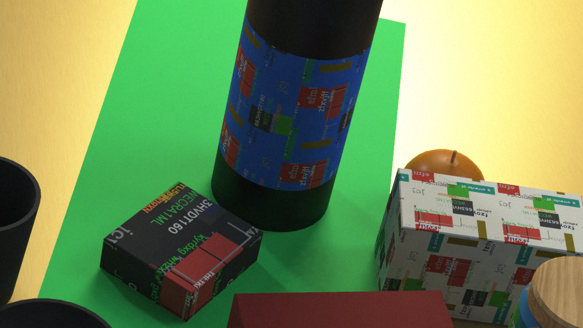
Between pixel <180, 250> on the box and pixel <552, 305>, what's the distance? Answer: 266 mm
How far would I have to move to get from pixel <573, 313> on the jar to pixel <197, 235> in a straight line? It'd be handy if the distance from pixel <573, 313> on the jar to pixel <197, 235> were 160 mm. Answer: 278 mm
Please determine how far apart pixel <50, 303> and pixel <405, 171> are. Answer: 258 mm
